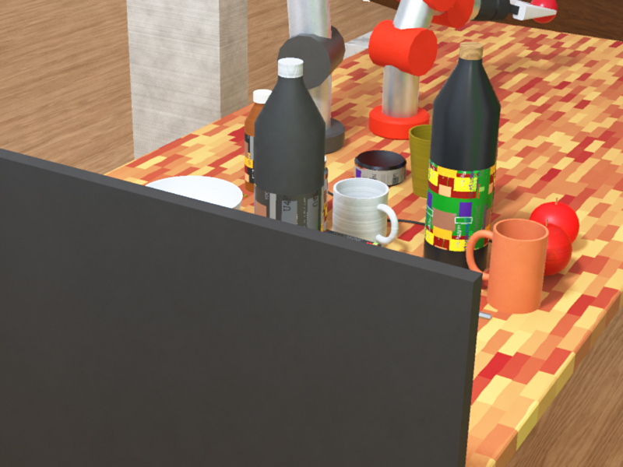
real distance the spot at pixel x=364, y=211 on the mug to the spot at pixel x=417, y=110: 52.8 centimeters
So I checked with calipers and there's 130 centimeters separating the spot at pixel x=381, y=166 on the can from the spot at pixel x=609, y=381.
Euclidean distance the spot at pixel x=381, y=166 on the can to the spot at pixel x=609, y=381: 130 centimeters
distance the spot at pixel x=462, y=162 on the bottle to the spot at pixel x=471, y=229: 9.6 centimeters
